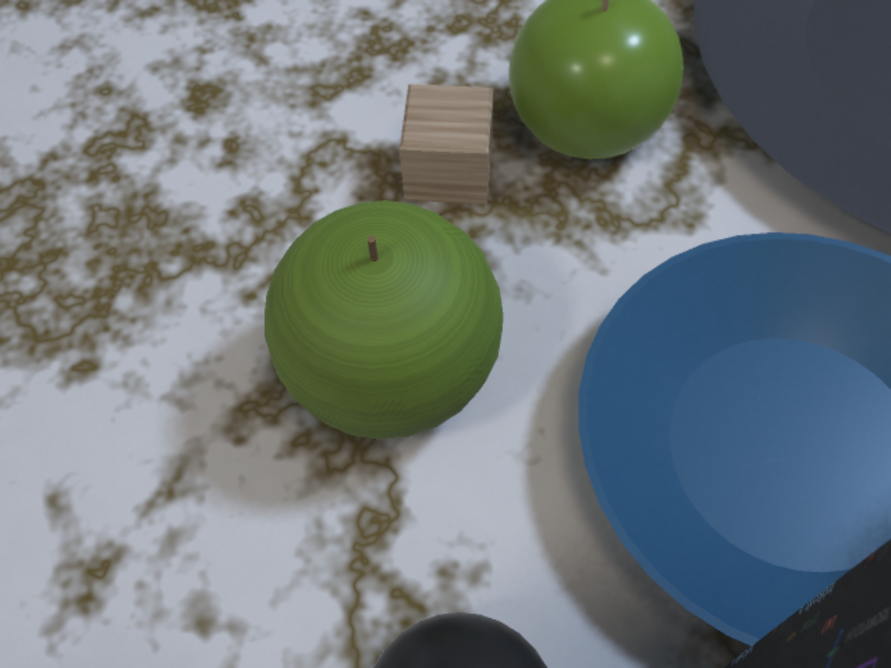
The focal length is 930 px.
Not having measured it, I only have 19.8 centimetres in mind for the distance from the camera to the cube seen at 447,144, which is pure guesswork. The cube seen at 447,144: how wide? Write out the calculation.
Distance from the camera ≈ 36.2 cm
Edge pixels: (401, 141), (490, 146)
Apparent size = √((490 - 401)² + (146 - 141)²) = 89 px
Actual size = distance from the camera × apparent size / focal length = 36.2 × 89 / 930 = 3.5 cm
